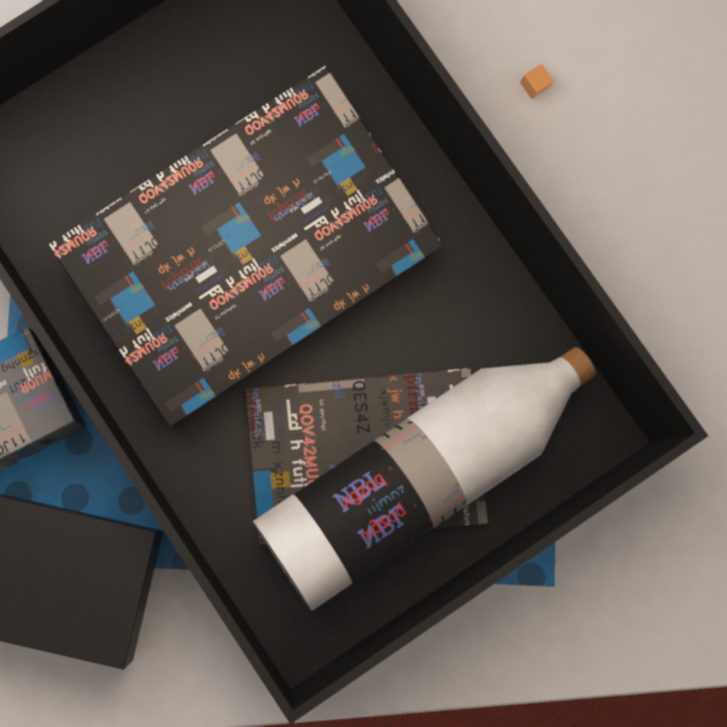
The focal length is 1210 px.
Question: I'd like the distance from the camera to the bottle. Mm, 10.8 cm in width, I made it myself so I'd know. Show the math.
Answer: Physical size = 10.8 cm (your figure)
Opposite edges: (405, 419), (463, 505)
Apparent size = √((463 - 405)² + (505 - 419)²) = 104 px
Depth = focal length · physical size / apparent size = 1210 · 10.8 / 104 = 125.7 cm
